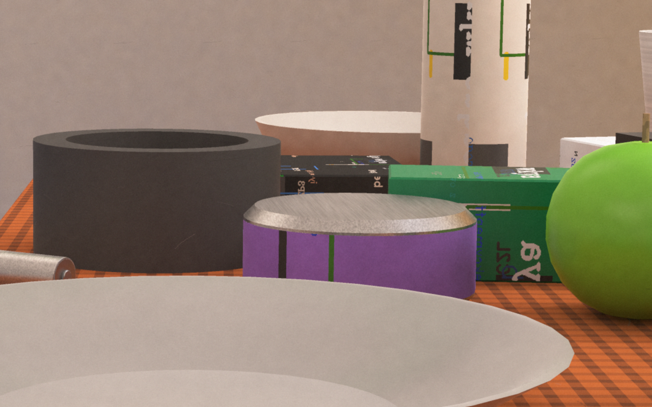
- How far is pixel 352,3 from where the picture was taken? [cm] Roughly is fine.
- 375 cm
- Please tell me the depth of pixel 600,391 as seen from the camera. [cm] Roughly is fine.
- 57 cm
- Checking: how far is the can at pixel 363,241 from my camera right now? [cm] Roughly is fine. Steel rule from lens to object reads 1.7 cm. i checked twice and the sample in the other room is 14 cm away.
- I think there's been a mix-up: it looks like 67 cm, not 1.7 cm.
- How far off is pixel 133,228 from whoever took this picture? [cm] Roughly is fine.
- 76 cm
